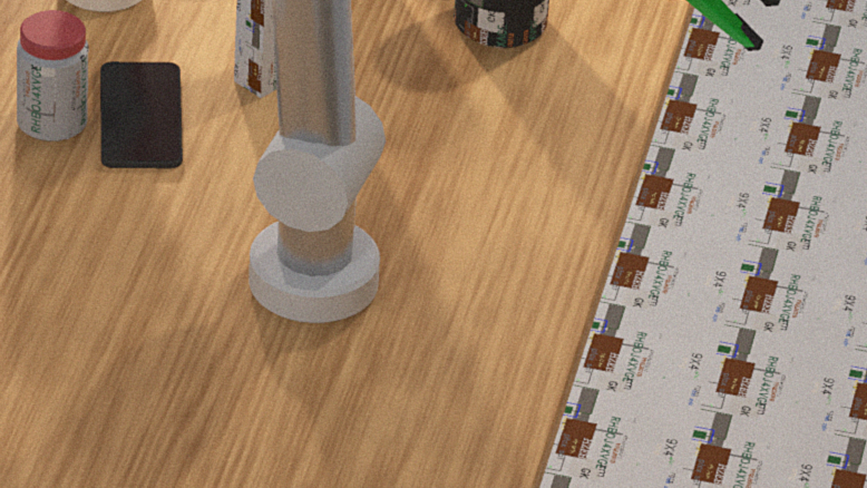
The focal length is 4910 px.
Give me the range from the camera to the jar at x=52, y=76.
About 4.18 m.

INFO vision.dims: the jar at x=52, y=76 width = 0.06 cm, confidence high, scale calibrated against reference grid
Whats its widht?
0.06 cm can't be right. It looks like about 0.06 m.

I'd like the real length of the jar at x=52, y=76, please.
About 0.11 m.

